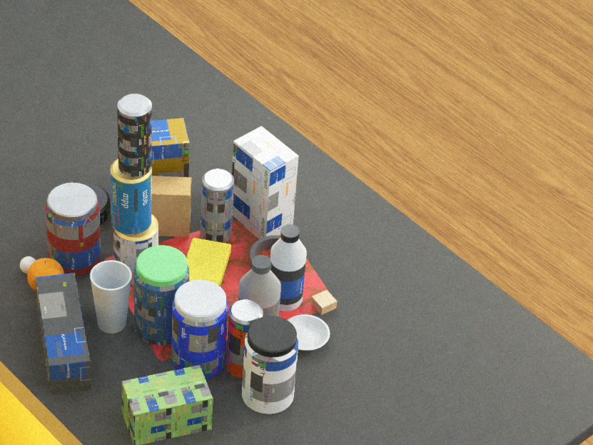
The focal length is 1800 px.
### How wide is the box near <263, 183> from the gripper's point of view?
Around 0.11 meters.

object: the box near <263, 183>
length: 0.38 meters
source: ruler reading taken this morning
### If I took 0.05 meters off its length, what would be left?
0.33 meters.

